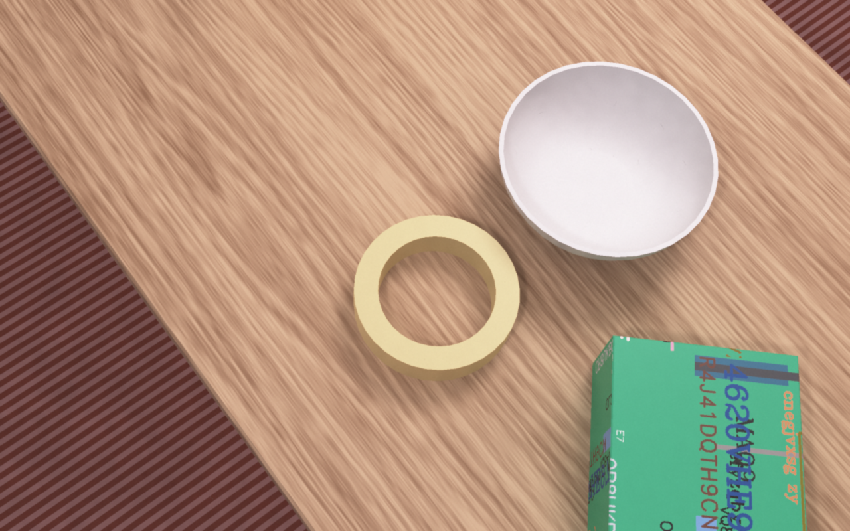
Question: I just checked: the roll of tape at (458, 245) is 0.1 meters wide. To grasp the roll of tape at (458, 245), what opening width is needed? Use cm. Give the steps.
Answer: Actual size = 10.0 cm (given)
So the width is 10.0 cm.
